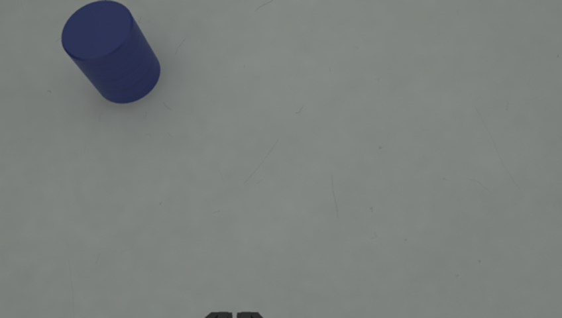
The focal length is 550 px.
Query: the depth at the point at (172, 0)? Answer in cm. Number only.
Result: 39.6
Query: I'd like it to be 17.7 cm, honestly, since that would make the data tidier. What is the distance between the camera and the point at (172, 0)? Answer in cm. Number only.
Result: 39.6
